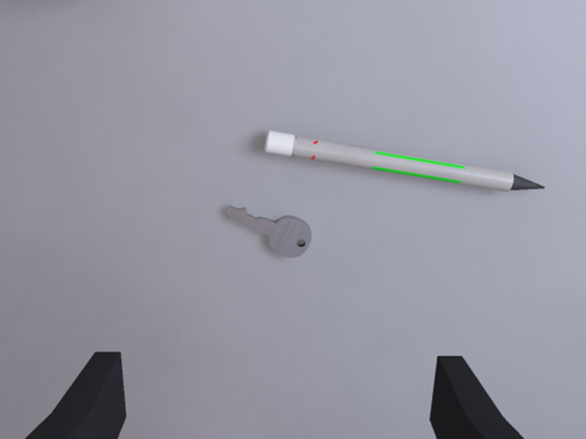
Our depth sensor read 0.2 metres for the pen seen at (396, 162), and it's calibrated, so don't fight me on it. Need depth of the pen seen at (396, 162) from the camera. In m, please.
0.2
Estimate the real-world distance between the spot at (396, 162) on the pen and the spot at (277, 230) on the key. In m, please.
0.05
